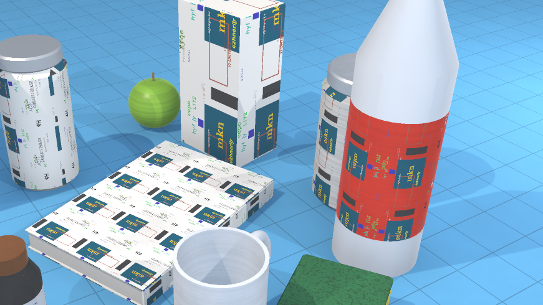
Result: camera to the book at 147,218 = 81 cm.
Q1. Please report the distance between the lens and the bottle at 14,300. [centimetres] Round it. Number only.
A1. 60

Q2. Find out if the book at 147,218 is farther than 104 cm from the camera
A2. no

